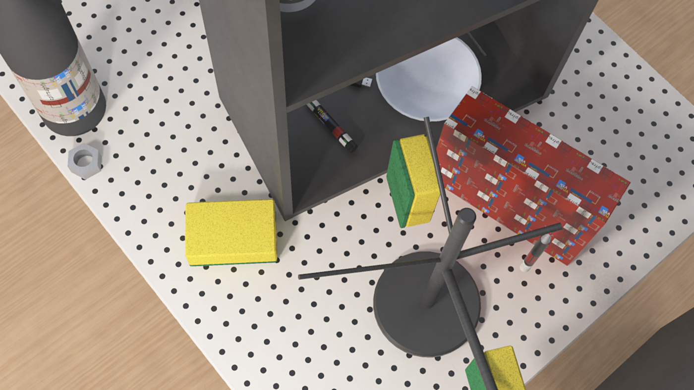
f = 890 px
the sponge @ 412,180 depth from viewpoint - 90 cm
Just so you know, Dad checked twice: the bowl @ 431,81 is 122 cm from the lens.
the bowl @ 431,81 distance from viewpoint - 122 cm
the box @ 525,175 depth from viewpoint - 102 cm
